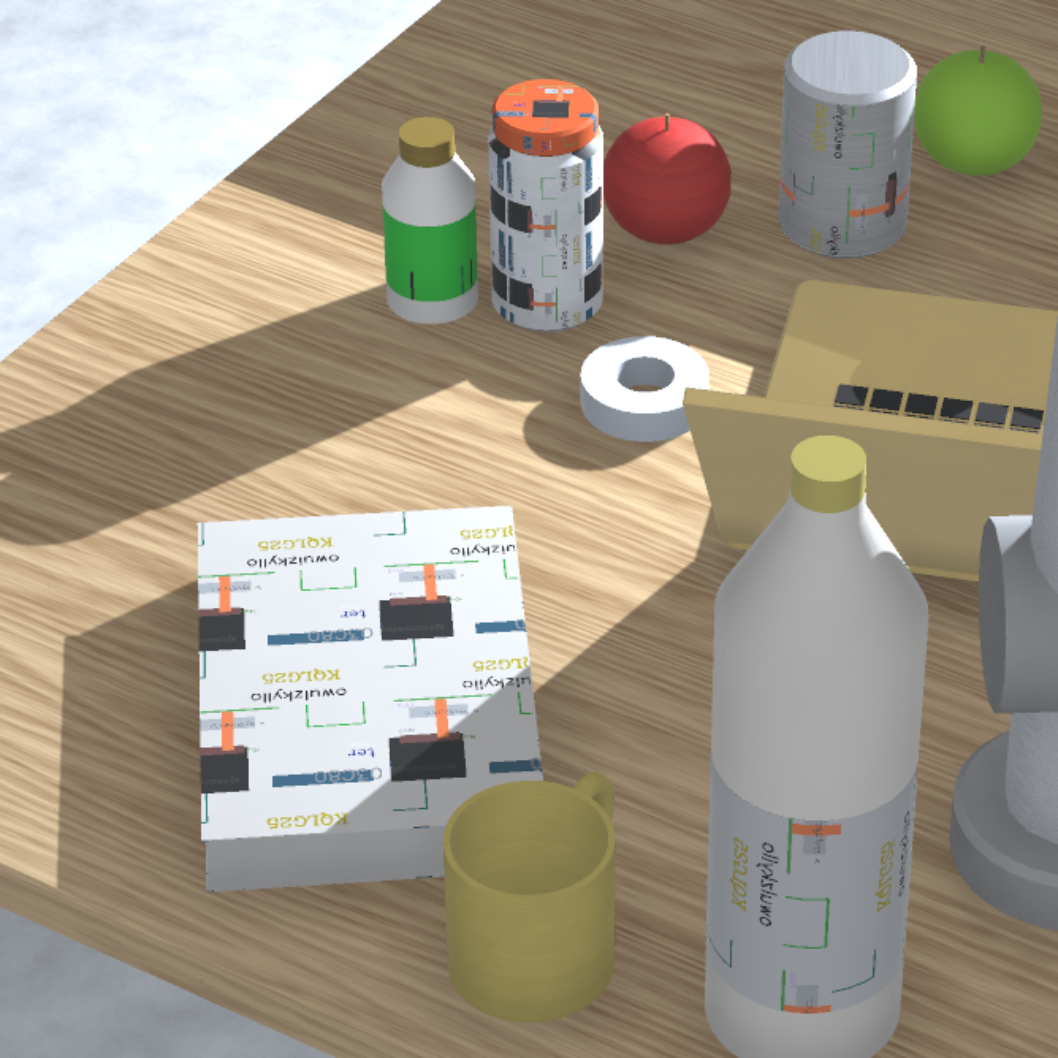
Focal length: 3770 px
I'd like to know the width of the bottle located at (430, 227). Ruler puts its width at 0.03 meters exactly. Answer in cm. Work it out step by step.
Physical span ≈ 3.0 cm, as given
Answer: 3.0 cm
